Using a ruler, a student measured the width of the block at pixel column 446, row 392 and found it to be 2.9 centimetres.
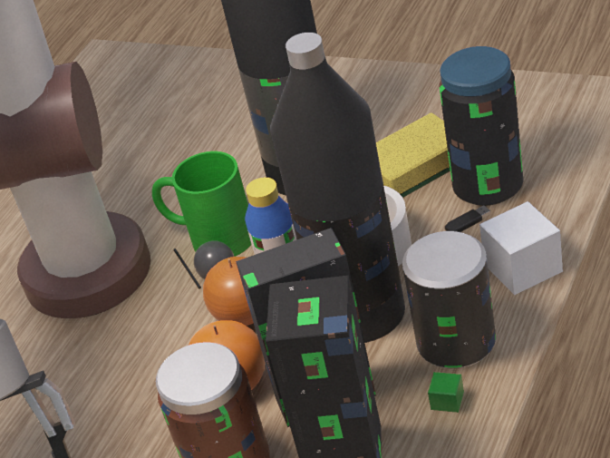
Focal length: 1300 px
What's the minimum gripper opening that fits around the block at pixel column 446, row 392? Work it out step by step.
Real size ≈ 2.9 cm (given)
Answer: 2.9 cm
